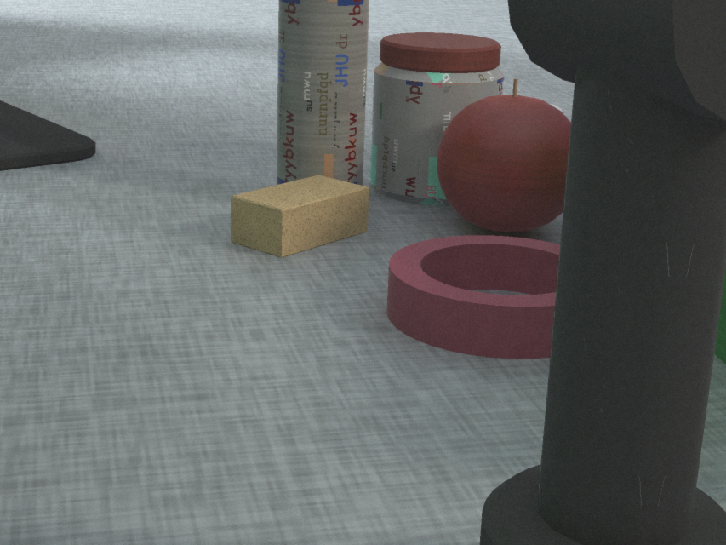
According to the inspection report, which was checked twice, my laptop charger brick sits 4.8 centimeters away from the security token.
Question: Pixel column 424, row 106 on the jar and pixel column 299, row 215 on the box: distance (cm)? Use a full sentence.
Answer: Measured in 3D, the distance from pixel column 424, row 106 on the jar to pixel column 299, row 215 on the box is 13.1 centimeters.

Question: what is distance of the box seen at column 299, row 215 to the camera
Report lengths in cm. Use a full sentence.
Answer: Relative to the camera, the box seen at column 299, row 215 sits at a depth of 65.3 centimeters.

